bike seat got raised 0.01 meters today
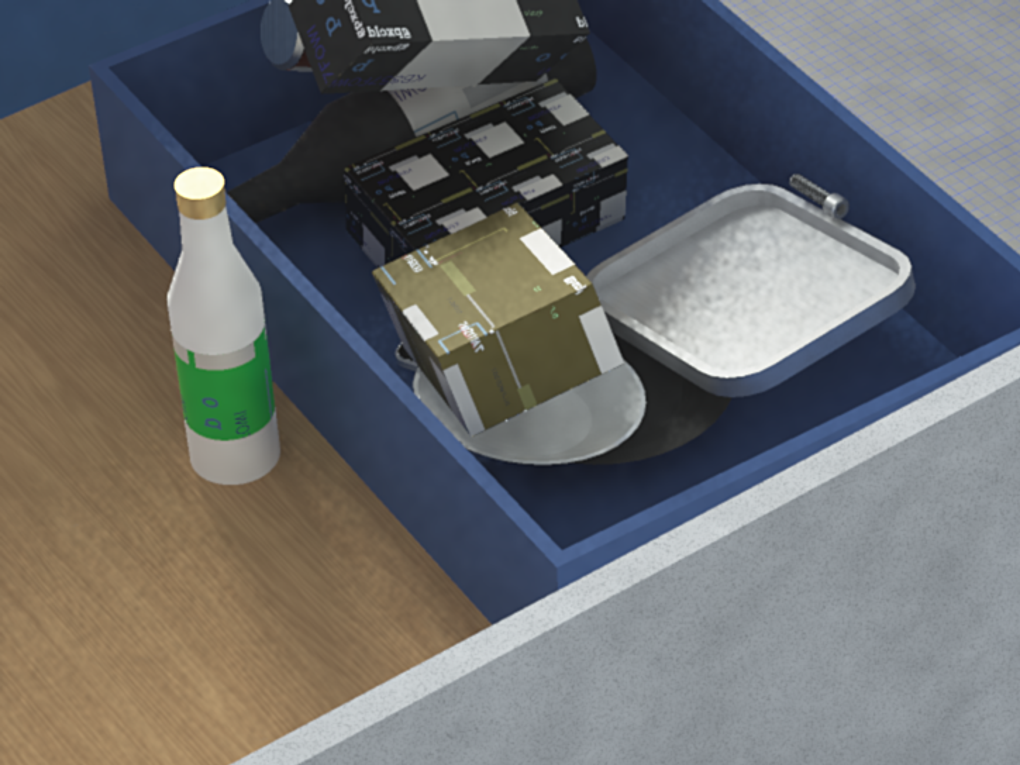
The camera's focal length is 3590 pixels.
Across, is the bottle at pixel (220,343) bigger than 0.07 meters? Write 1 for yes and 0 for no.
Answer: 0
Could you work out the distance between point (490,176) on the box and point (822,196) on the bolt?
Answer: approximately 0.23 meters
